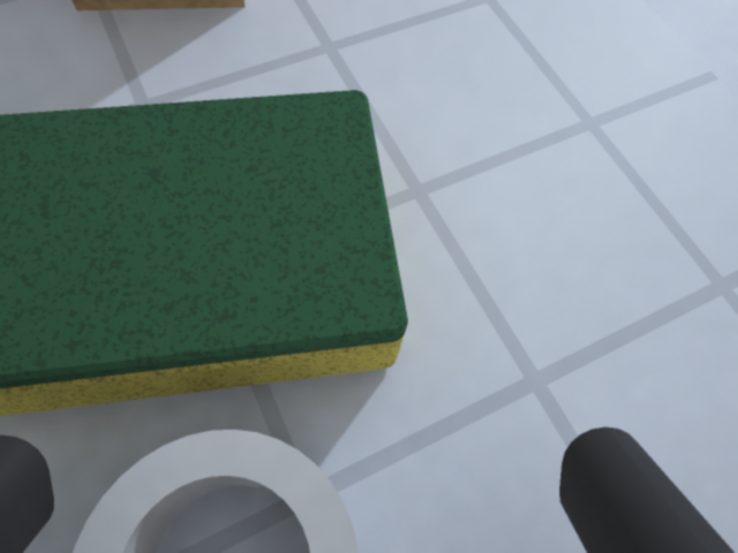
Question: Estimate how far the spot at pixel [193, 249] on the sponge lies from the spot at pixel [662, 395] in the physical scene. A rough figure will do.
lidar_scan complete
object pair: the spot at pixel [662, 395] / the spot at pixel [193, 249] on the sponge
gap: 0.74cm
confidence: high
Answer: It looks closer to 11cm, so I'd double-check that 0.74cm.

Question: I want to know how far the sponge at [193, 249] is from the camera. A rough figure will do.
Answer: Roughly 11cm from the viewpoint.

